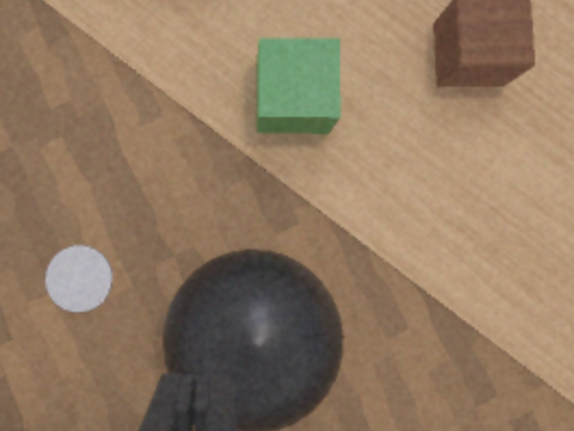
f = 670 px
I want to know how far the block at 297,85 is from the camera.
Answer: 21.9cm or so.
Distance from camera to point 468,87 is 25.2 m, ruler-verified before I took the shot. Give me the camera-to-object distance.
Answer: That 25.2 m doesn't fit this picture. I'd estimate 25.2cm.
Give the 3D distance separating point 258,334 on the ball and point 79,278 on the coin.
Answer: My estimate is 8.4cm.
